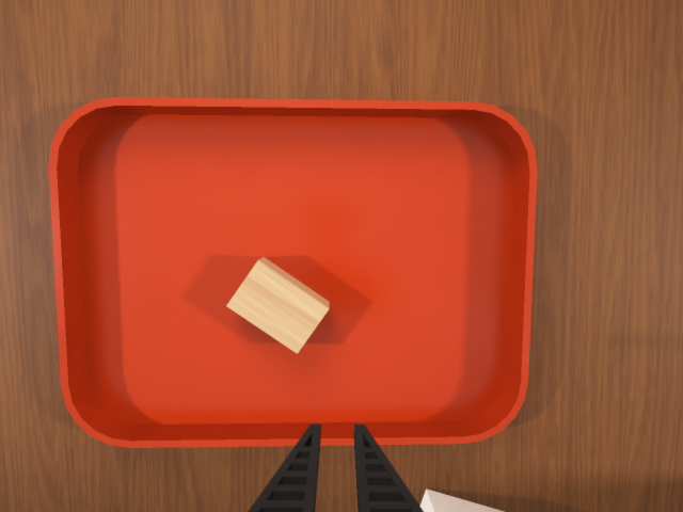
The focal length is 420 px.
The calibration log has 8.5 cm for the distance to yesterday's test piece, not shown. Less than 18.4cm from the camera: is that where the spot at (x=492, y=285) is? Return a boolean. false
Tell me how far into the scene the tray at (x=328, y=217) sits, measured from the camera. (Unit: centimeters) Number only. 23.5
